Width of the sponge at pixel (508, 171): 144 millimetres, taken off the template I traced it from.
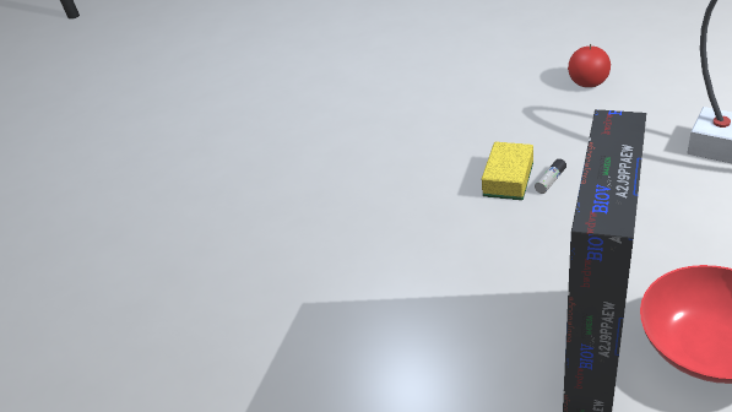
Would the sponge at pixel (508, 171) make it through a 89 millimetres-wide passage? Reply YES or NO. NO.
